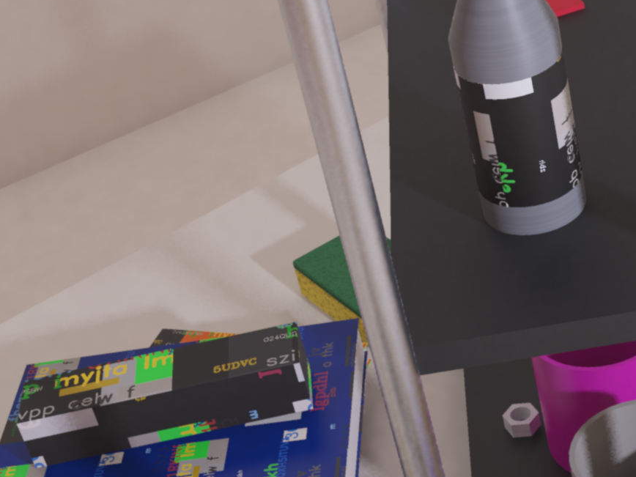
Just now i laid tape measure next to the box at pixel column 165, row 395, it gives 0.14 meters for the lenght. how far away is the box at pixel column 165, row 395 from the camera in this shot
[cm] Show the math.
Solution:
Actual size ≈ 14.0 cm (your figure)
Edges: (18, 426), (308, 364)
Apparent size = sqrt((308 - 18)^2 + (426 - 364)^2) = 297 px
Focal length ≈ 1610 px
Depth = focal length * actual size / apparent size = 1610 * 14.0 / 297 = 75.9 cm
